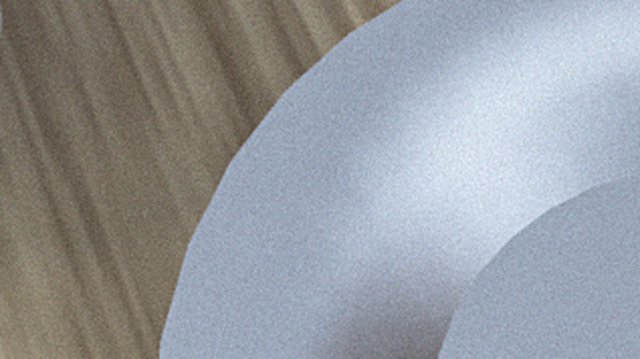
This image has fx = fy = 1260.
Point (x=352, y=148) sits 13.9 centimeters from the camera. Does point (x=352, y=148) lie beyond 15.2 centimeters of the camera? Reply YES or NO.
NO.
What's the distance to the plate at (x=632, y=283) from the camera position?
~14.1 centimeters.
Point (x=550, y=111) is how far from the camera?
~14.7 centimeters.
